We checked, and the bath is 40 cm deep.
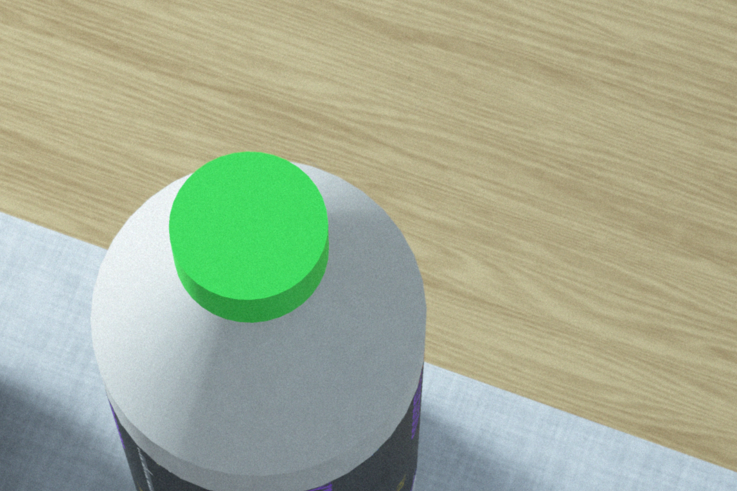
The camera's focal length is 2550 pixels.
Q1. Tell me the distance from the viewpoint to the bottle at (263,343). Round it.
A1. 50 cm

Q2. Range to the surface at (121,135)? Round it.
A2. 156 cm

